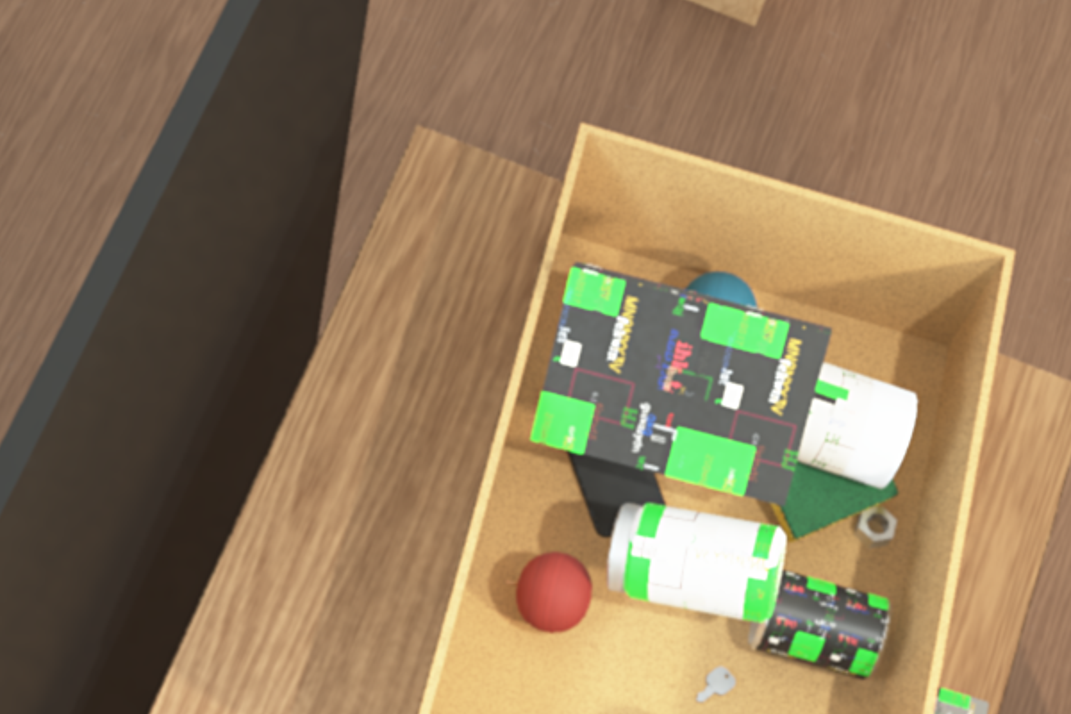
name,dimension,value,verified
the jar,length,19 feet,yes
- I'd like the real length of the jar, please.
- It looks closer to 0.5 feet, so I'd double-check that 19 feet.
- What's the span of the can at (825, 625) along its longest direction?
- 0.3 feet
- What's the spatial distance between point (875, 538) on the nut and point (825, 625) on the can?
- 0.5 feet
